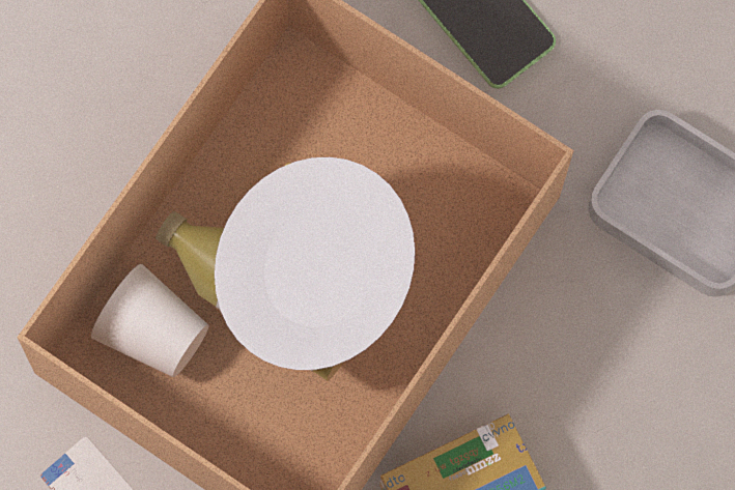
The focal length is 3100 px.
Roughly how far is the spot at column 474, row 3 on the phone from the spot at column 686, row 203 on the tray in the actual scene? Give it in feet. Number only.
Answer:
0.9
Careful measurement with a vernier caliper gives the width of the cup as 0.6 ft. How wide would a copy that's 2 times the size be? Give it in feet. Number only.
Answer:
1.2
